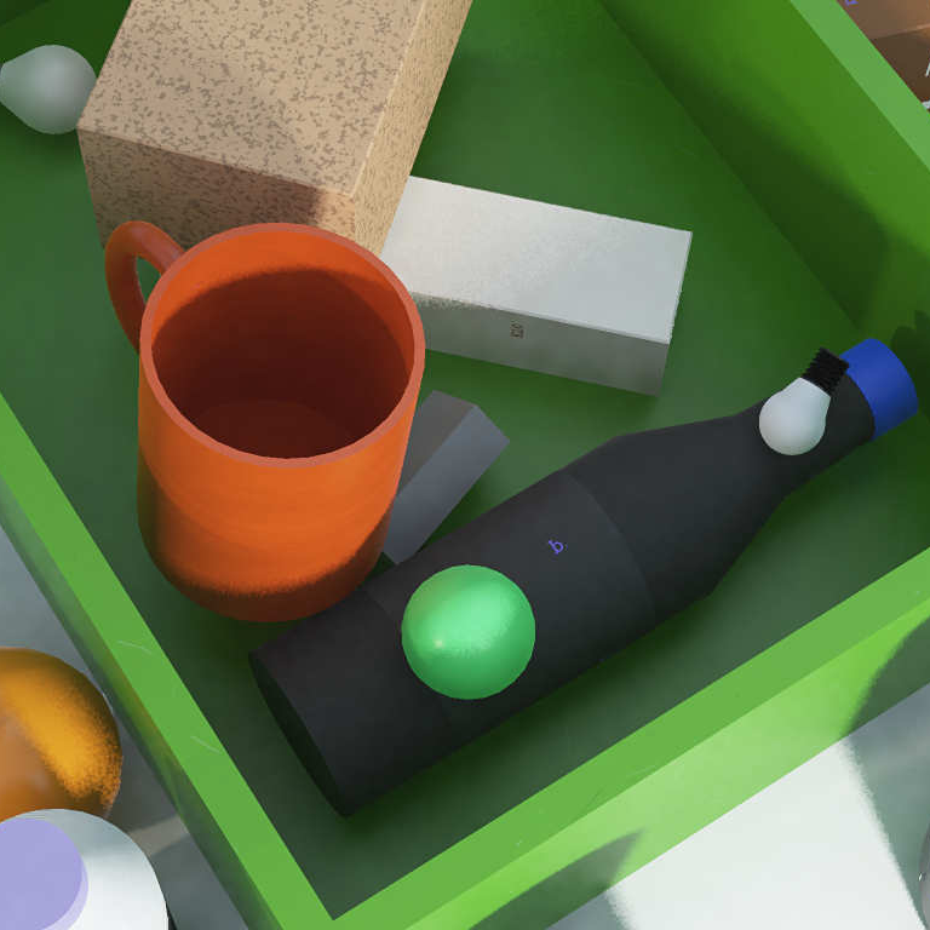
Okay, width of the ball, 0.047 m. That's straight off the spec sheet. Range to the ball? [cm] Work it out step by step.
True size = 4.7 cm (your figure)
Edges: (402, 632), (534, 632)
Size in the image = 534 - 402 = 132 px
Focal length ~ 2480 px
Depth = focal length * true size / size in the image = 2480 * 4.7 / 132 = 88.3 cm
